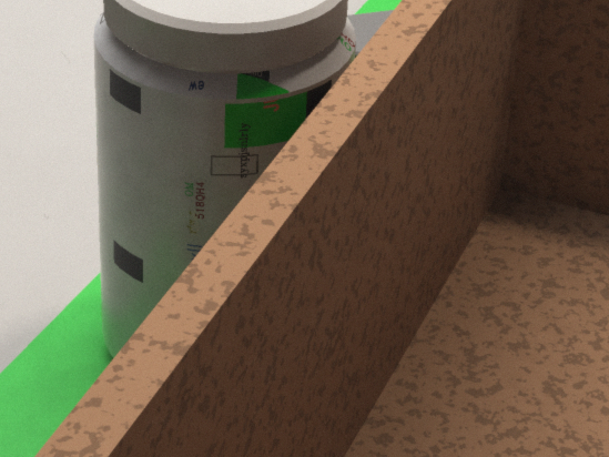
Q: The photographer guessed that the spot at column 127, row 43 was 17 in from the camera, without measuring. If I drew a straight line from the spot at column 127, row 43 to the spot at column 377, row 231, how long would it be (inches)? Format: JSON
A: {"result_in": 3.3}
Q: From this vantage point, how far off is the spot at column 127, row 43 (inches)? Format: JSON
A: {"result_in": 18.6}
